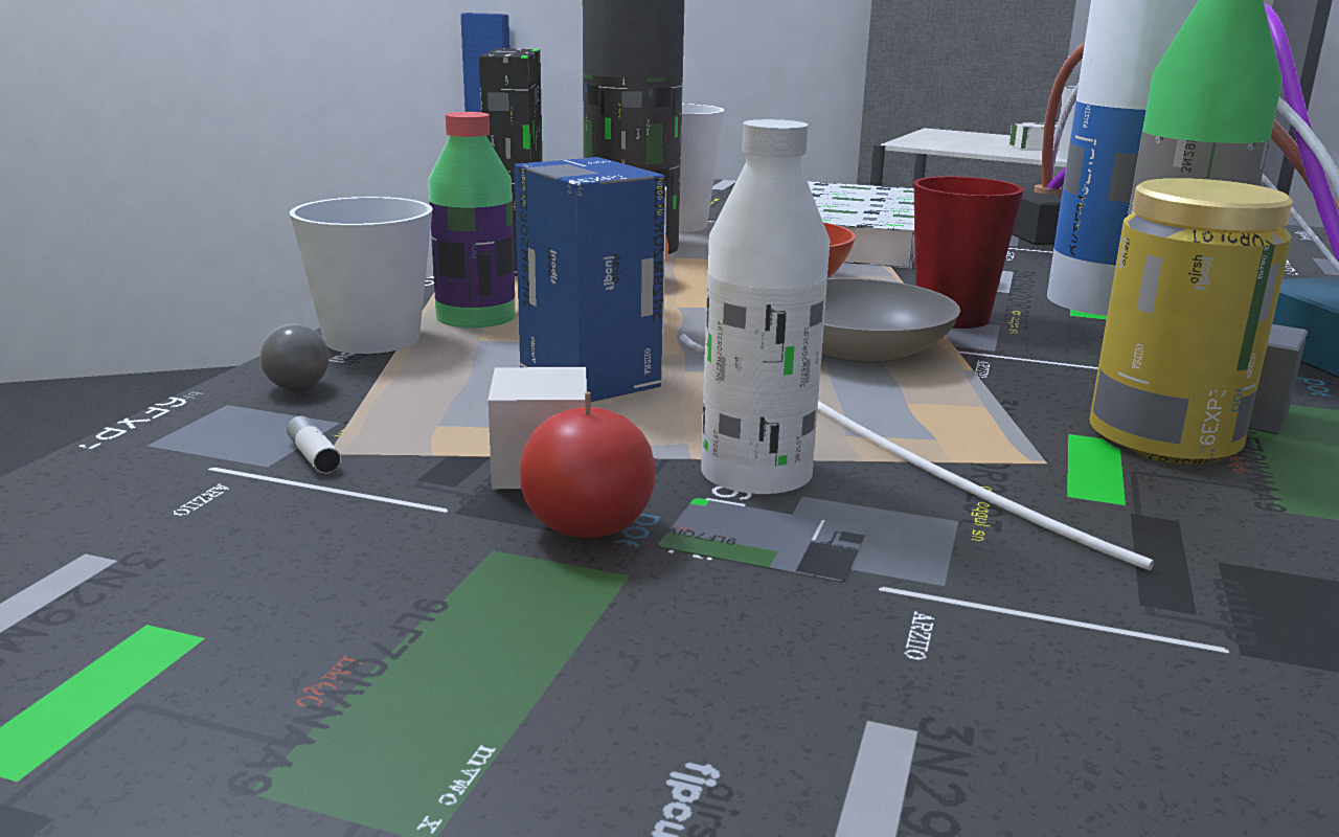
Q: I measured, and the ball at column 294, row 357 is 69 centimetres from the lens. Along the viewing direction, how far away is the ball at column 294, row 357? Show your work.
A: Distance ≈ 69.0 cm (your figure)
Answer: 69.0 cm
